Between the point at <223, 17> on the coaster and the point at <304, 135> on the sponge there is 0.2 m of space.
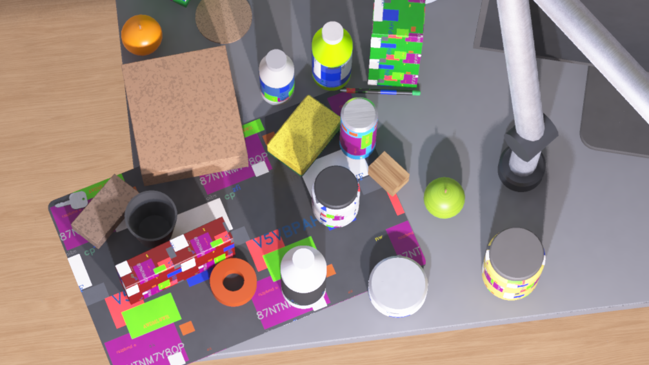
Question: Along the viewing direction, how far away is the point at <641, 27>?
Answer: 2.6 m.

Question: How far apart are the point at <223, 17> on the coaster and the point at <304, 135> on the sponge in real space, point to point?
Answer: 0.2 m.

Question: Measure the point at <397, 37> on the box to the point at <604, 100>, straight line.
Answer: 0.3 m.

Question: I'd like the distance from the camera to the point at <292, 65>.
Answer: 2.8 m.

